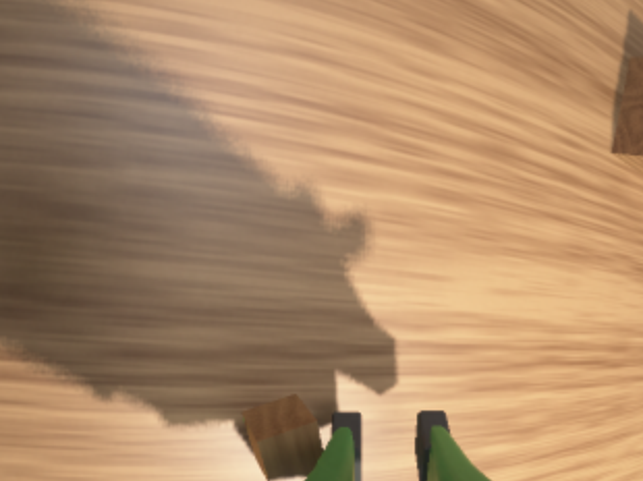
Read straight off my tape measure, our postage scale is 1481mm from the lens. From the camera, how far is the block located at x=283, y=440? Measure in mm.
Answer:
143
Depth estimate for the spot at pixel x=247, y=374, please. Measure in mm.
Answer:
157
